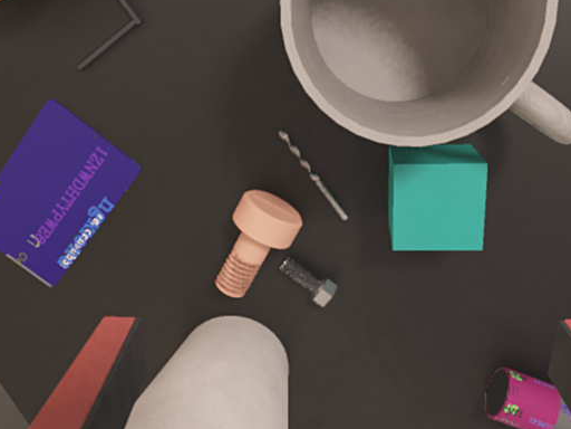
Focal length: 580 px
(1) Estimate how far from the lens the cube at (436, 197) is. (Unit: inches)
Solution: 9.3 in
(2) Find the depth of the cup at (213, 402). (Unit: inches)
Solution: 8.9 in
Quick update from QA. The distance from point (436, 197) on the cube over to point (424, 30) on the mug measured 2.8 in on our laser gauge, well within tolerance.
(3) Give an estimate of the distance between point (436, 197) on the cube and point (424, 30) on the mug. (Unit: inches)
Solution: 2.8 in
